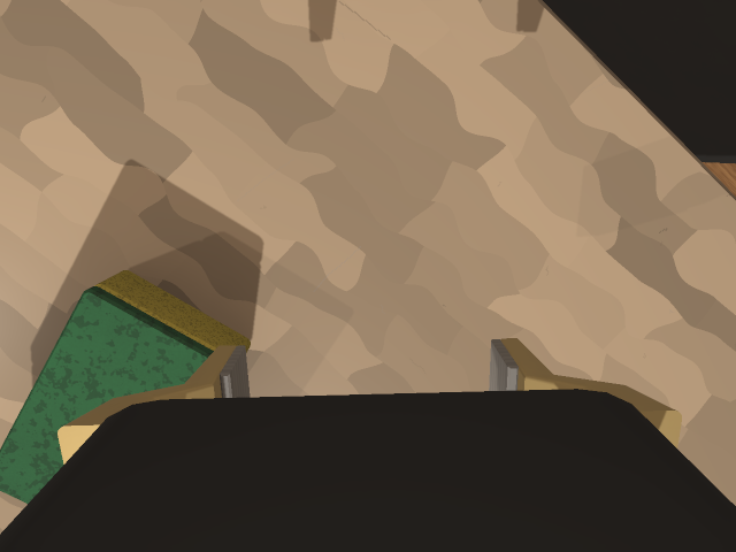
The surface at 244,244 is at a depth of 207mm.
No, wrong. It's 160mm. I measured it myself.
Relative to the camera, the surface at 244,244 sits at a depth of 160mm.
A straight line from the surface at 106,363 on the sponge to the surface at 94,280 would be 33mm long.
